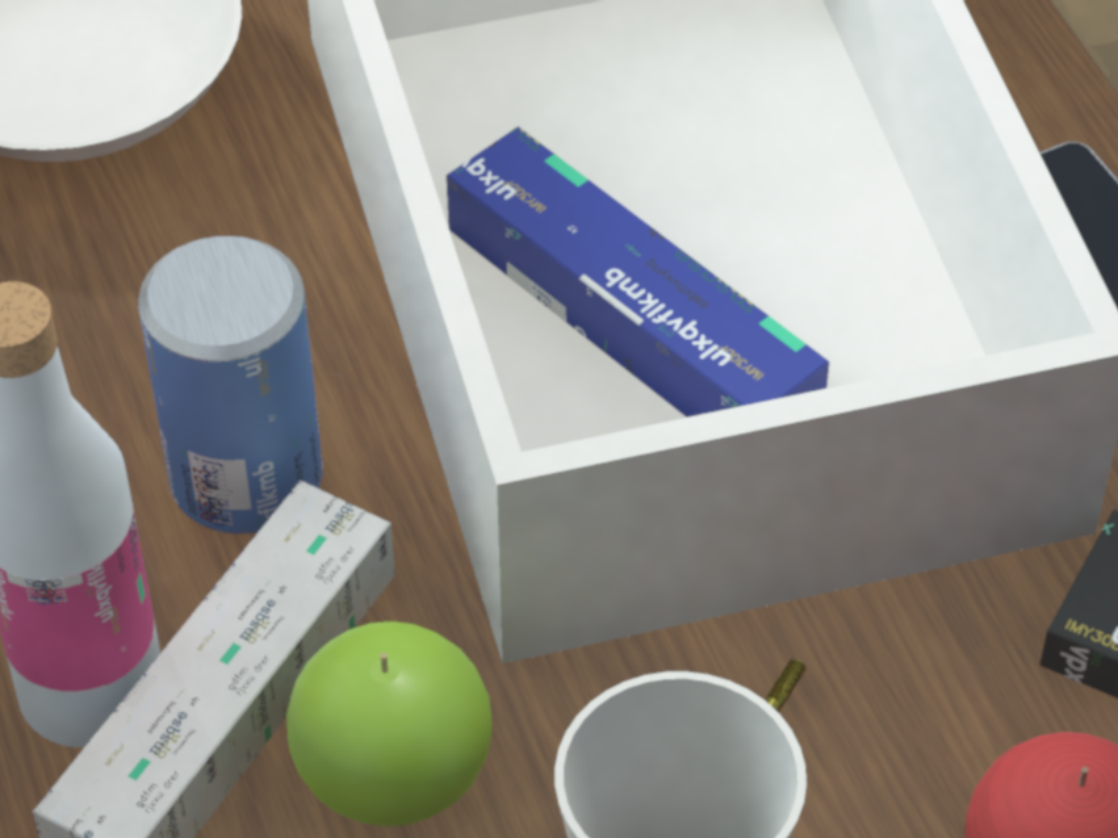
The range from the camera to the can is 47.1 inches.
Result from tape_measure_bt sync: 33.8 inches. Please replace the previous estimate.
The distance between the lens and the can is 33.8 inches.
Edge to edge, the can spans 1.8 inches.
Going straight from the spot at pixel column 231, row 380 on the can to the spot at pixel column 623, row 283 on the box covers 5.7 inches.
